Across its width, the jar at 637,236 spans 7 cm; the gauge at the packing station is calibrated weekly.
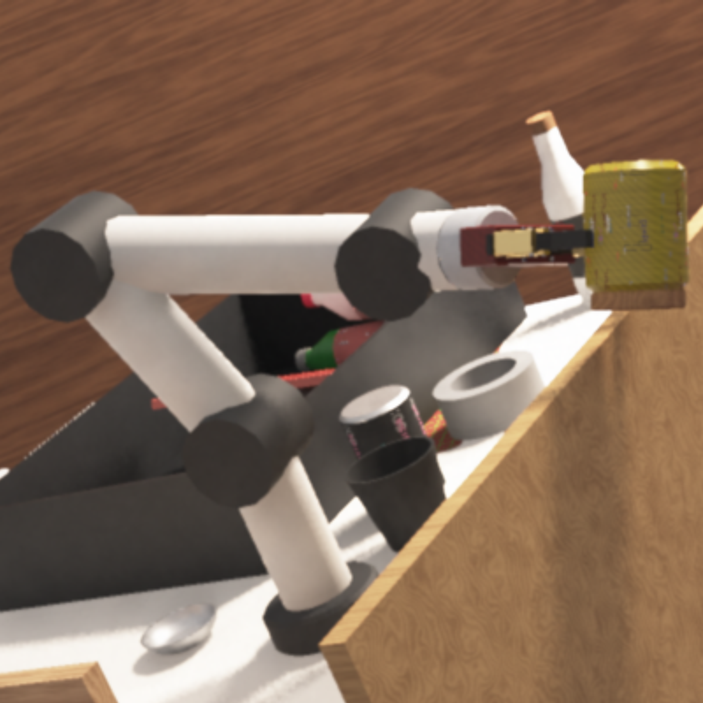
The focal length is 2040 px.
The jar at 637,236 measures 7 cm across.
